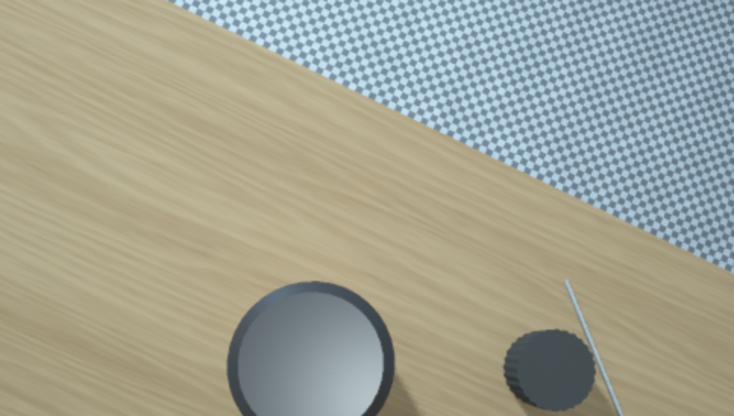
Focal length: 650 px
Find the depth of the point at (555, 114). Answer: 137.7 cm
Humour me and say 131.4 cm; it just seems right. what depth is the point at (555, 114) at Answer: 137.7 cm
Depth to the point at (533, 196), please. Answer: 35.5 cm
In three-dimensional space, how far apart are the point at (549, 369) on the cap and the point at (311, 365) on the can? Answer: 15.1 cm
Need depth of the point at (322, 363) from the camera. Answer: 20.3 cm
